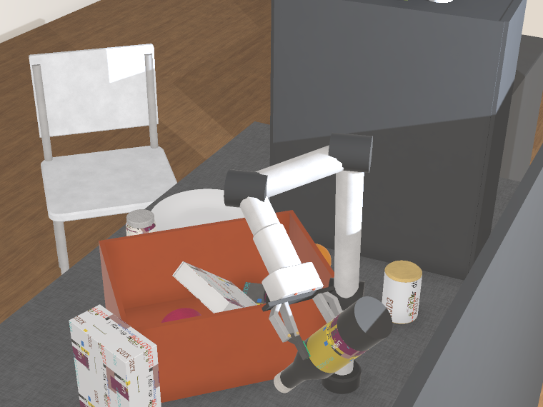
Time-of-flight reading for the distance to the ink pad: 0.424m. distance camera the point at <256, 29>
5.766m
